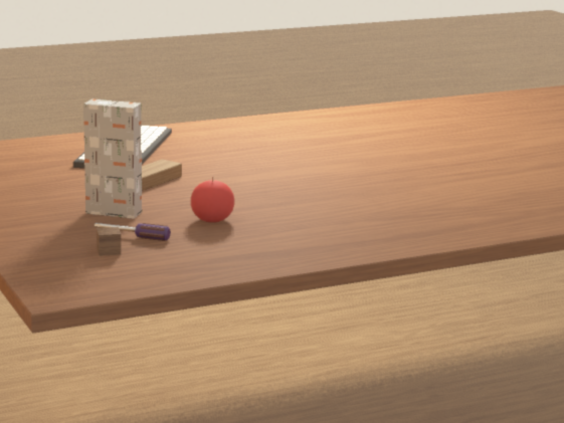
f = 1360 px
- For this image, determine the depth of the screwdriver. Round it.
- 230 centimetres
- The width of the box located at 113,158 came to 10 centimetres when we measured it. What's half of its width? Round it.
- 5 centimetres
